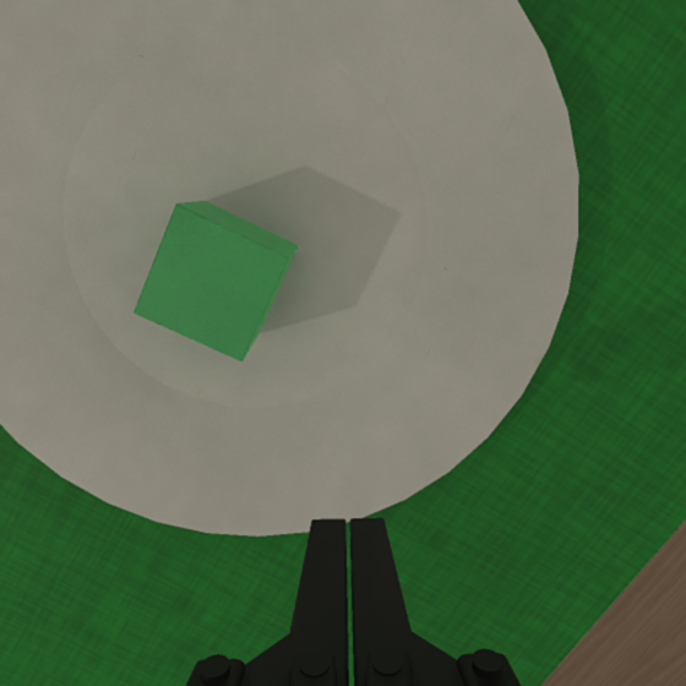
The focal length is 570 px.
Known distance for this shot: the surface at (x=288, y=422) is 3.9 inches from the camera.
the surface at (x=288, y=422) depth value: 3.9 inches
